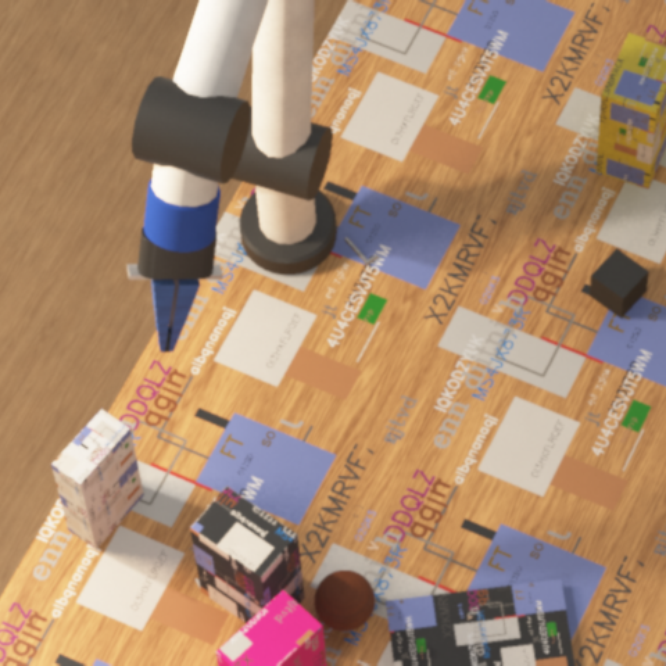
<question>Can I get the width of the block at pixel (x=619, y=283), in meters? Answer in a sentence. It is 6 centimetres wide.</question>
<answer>The block at pixel (x=619, y=283) measures 0.06 metres across.</answer>
